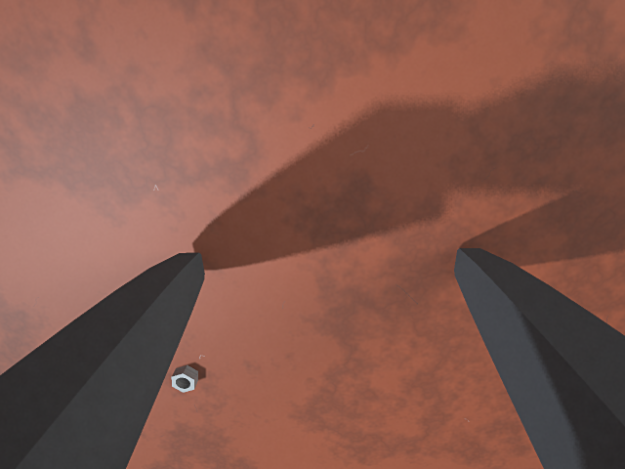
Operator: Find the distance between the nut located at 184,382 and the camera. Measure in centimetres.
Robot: approximately 16.2 cm
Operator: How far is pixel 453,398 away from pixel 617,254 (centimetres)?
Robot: approximately 8.6 cm
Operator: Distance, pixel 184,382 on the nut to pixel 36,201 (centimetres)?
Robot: approximately 9.1 cm
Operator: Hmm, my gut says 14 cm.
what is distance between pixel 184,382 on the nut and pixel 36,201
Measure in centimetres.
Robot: approximately 9.1 cm
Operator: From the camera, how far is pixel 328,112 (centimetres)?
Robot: approximately 11.3 cm
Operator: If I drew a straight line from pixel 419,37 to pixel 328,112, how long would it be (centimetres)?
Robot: approximately 3.2 cm
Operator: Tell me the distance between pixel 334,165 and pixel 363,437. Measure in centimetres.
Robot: approximately 13.1 cm
